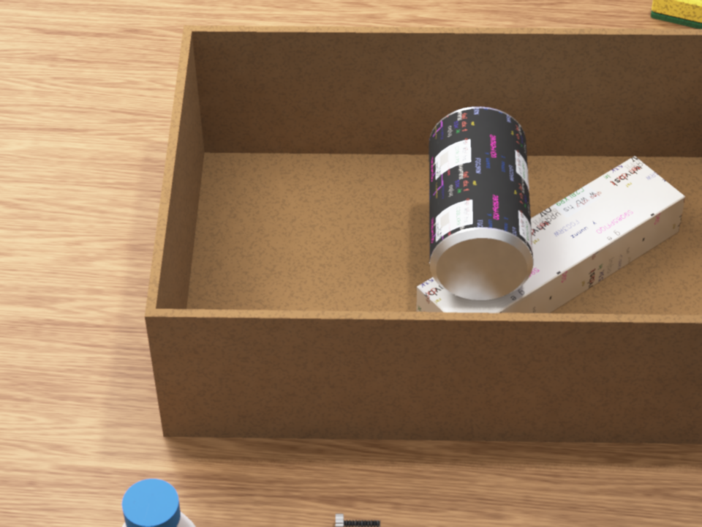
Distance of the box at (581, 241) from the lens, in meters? Approx. 1.177 meters.
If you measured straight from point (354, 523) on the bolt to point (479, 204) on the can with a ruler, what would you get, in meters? Approx. 0.215 meters.
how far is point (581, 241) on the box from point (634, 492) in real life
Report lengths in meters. Approx. 0.18 meters.
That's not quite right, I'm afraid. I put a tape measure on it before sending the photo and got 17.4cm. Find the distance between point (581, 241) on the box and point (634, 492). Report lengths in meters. 0.174 meters.
